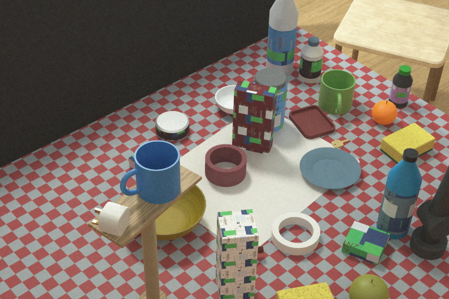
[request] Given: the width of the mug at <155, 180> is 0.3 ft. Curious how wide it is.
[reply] 0.3 ft
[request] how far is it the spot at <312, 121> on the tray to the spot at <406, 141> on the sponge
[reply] I get 0.9 ft.
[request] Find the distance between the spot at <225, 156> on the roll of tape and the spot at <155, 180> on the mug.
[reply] 2 ft
